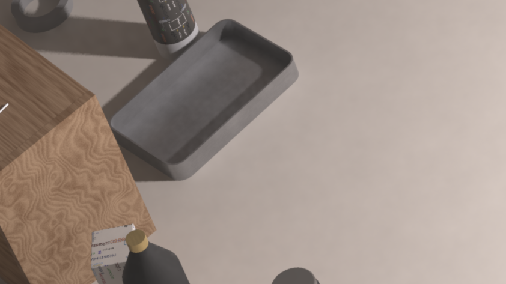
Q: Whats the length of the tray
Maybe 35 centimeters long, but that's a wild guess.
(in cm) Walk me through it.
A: Distance from the camera ≈ 458.9 cm
Opposite edges: (139, 157), (268, 40)
Size in the image = √((268 − 139)² + (157 − 40)²) = 174 px
Focal length ≈ 2820 px
Actual size = distance from the camera × size in the image / focal length = 458.9 × 174 / 2820 = 28.3 cm
